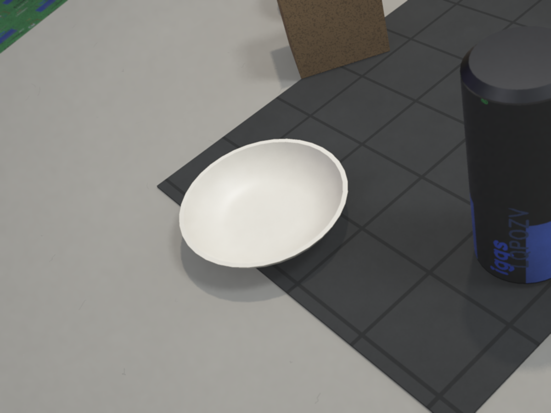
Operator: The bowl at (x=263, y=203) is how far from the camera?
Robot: roughly 0.475 m
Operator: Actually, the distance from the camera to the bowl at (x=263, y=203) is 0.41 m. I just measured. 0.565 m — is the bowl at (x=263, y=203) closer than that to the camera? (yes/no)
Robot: yes
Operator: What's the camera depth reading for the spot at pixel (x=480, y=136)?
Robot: roughly 0.279 m
